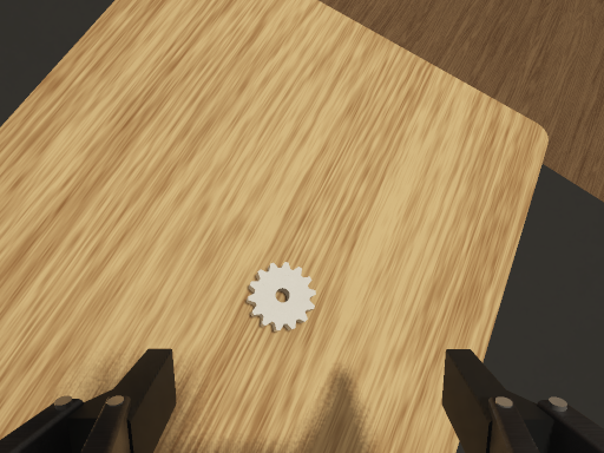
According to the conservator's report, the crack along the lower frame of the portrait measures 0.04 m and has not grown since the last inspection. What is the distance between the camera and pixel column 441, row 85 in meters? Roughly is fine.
about 0.34 m
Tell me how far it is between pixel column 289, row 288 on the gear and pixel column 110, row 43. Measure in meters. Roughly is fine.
about 0.21 m
